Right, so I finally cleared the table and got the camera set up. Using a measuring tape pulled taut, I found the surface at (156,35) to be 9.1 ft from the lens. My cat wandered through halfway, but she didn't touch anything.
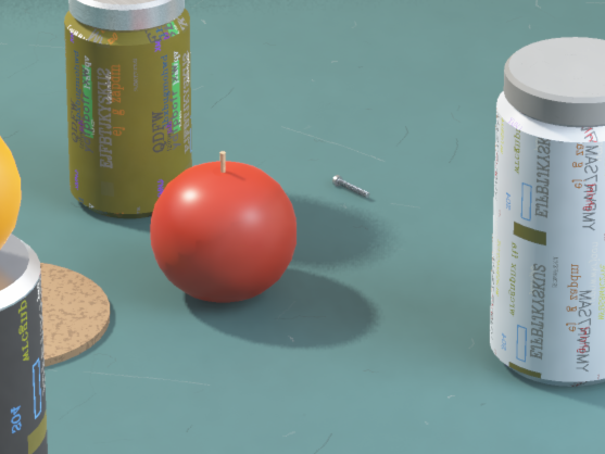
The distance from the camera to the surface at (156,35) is 9.1 ft.
